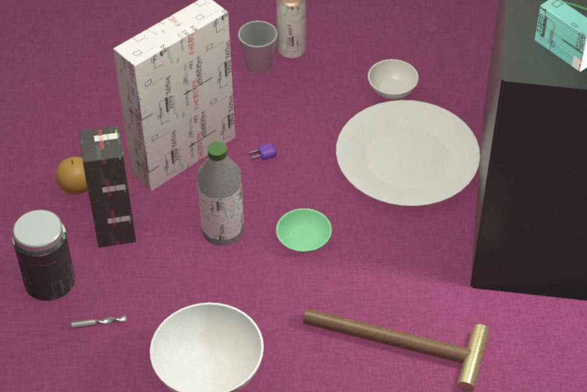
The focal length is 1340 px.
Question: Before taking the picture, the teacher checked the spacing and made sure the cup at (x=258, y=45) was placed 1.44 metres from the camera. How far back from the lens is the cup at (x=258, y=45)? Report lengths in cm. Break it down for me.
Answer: Depth: about 144.0 cm (your figure)
So the depth is 144.0 cm.
